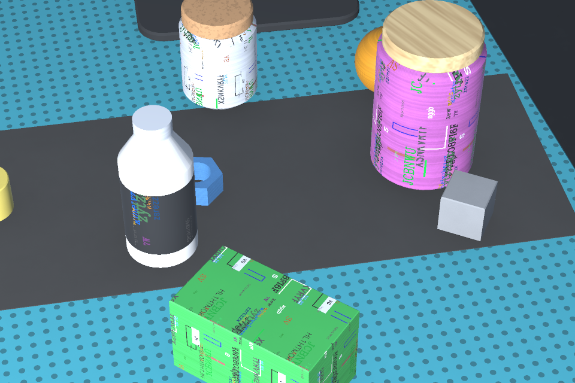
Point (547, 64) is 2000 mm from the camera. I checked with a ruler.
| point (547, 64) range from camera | 2000 mm |
